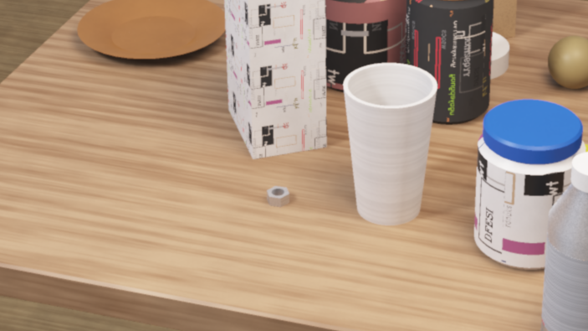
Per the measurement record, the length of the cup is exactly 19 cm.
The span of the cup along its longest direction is 19 cm.
